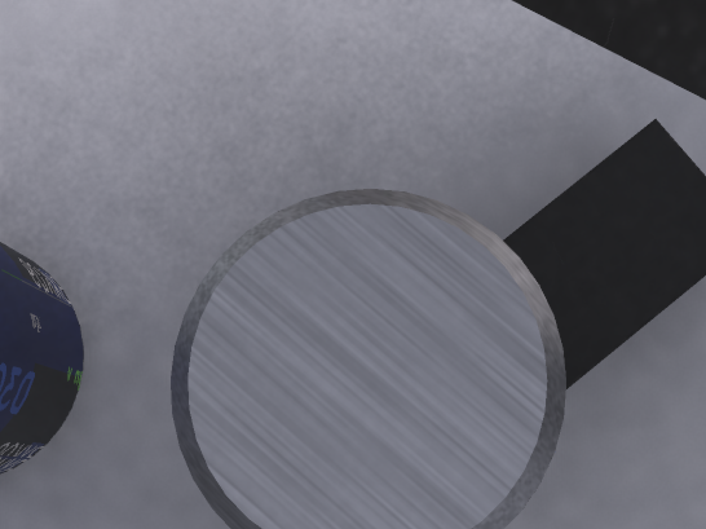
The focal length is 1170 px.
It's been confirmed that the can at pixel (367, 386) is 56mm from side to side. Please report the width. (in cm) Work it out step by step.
Physical size = 5.6 cm (from the question)
So the width is 5.6 cm.
